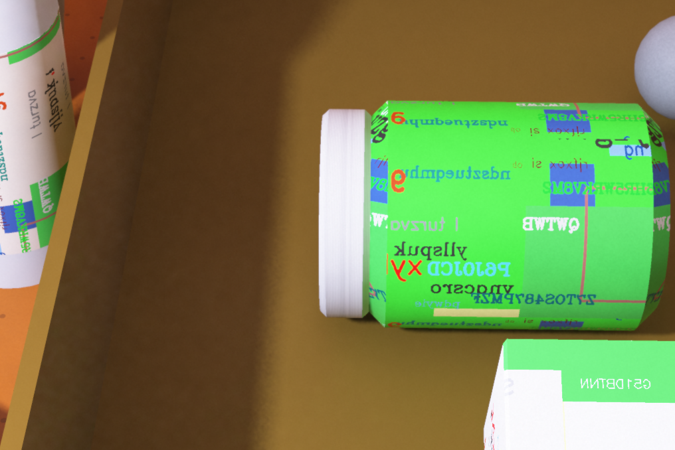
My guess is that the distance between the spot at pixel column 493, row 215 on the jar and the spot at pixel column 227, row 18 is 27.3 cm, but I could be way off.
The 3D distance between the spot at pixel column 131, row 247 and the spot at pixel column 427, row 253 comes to 12.2 cm.
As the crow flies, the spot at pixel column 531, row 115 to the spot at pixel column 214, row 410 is 13.1 cm.
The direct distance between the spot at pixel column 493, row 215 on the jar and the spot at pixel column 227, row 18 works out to 22 cm.
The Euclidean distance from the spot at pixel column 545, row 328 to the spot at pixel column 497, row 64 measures 16.2 cm.
